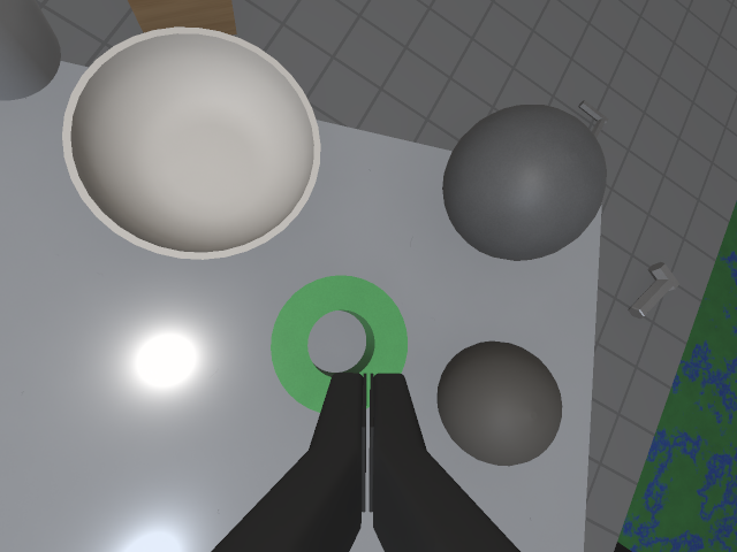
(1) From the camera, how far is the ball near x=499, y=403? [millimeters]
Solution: It's about 162 mm away.
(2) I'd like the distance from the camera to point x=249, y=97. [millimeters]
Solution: About 194 mm from the camera.
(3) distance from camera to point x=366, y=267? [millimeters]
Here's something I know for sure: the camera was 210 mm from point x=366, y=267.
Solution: 210 mm from the camera.
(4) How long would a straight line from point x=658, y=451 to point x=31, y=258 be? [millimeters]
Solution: 1499 mm
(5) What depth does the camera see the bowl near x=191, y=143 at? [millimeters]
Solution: 192 mm.
